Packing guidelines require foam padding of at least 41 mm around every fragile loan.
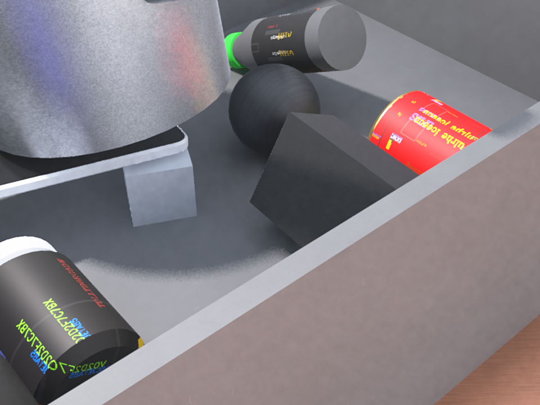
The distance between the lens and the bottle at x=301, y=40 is 538 mm.
